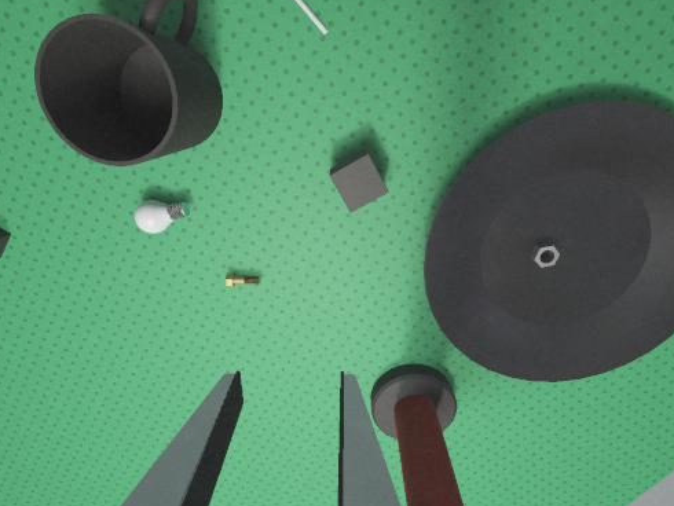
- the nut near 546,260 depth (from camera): 36.2 cm.
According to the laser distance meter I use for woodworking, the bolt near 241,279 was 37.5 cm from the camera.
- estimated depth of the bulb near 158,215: 33.8 cm.
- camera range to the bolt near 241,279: 37.5 cm.
